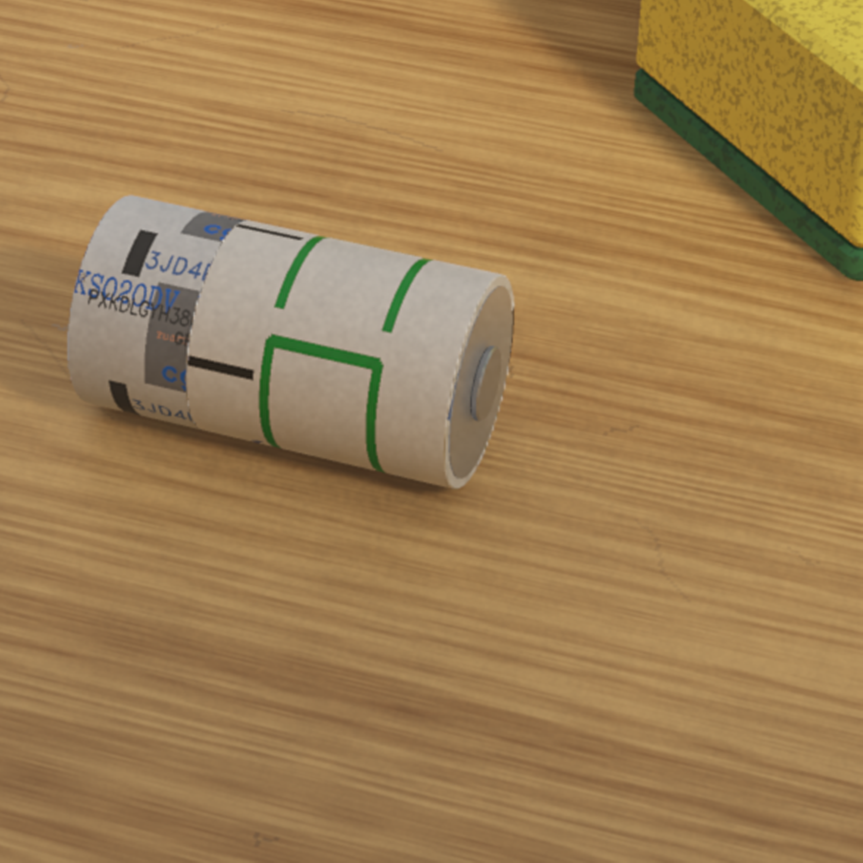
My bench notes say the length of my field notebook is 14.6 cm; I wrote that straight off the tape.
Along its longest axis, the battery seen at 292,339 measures 6.6 cm.
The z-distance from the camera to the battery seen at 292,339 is 47.4 cm.
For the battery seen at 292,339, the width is 3.2 cm.
